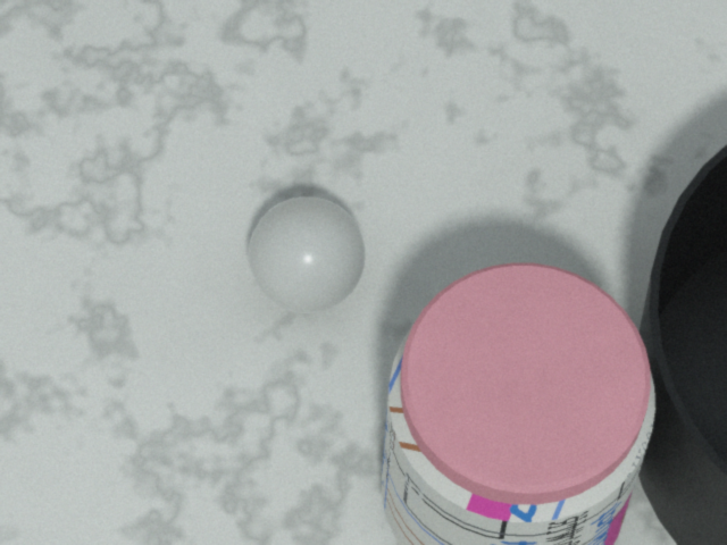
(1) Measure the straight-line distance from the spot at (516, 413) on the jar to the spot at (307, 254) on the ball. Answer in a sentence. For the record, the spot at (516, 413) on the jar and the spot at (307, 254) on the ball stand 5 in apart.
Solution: I get 5 in.
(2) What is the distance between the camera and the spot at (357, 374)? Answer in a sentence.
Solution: The depth is 40 in.
